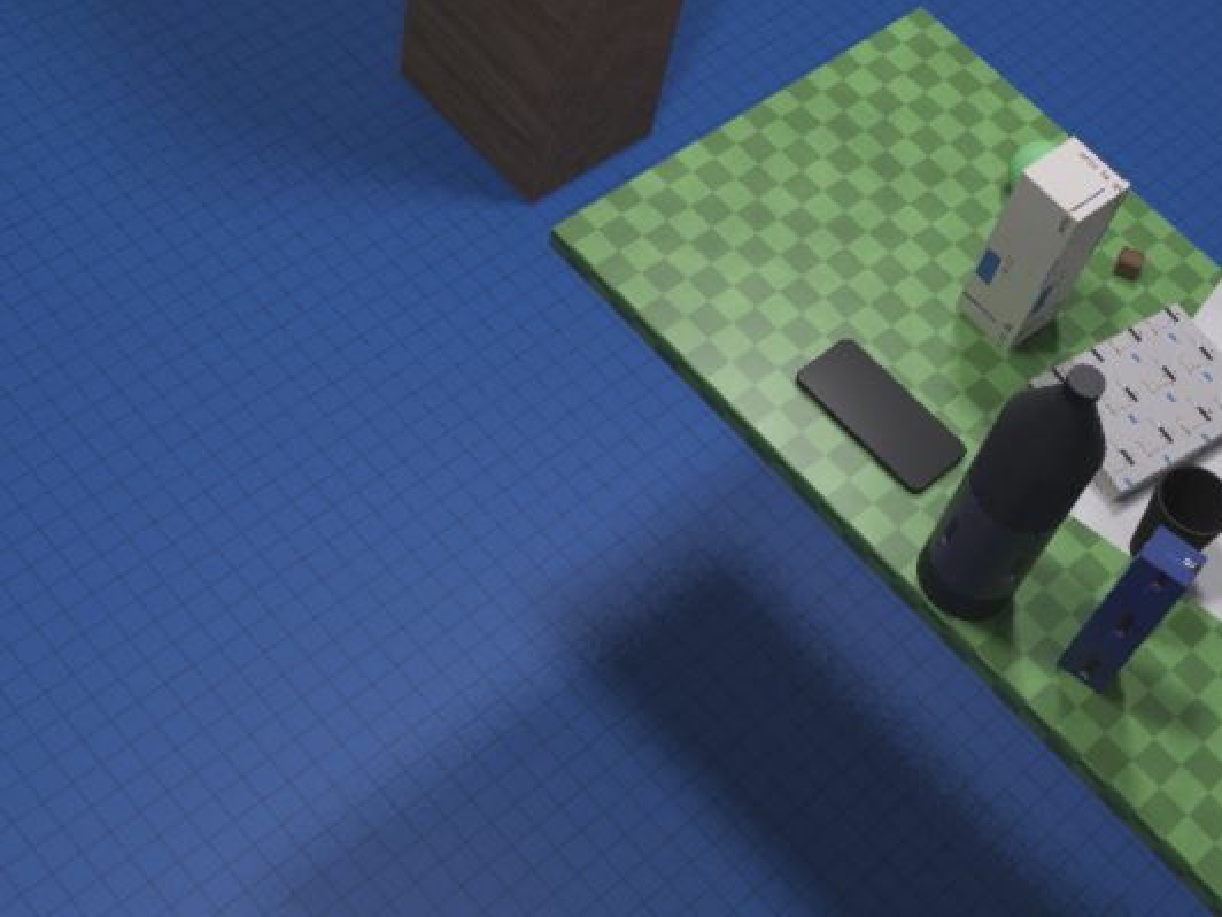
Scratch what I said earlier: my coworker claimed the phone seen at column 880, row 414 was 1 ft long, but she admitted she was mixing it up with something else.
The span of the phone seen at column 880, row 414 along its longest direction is 0.5 ft.
